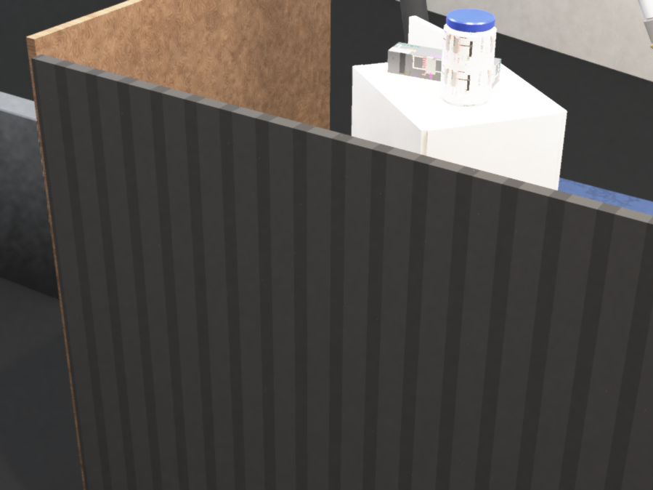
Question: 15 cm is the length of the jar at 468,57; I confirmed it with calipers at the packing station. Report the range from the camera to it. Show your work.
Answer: Actual size = 15.0 cm (given)
Opposite edges: (465, 106), (471, 8)
Apparent size = √((471 − 465)² + (106 − 8)²) = 98 px
Focal length ≈ 1160 px
Distance = focal length × actual size / apparent size = 1160 × 15.0 / 98 = 177.6 cm
